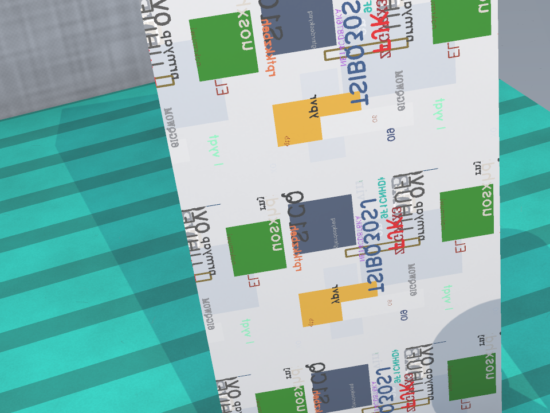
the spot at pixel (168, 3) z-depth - 24.7 cm
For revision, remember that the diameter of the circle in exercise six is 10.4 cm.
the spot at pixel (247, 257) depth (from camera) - 28.7 cm
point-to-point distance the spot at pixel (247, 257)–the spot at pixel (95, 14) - 37.7 cm
